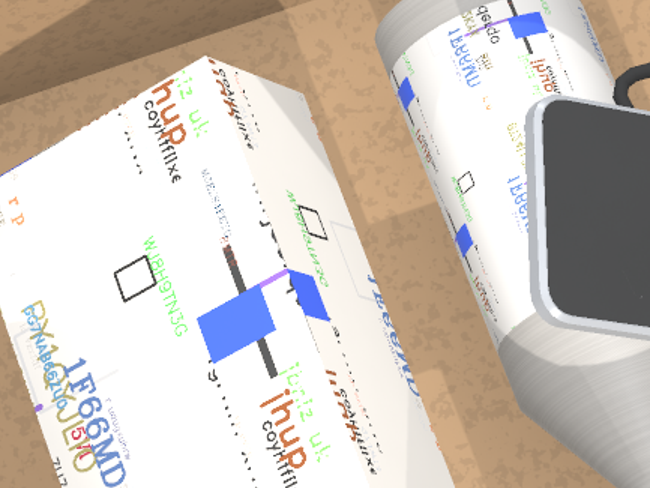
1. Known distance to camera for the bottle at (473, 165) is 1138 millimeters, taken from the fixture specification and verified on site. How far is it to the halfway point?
569 millimeters
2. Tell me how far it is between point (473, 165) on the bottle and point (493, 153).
8 millimeters
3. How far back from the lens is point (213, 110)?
1103 millimeters
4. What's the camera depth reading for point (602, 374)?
1110 millimeters
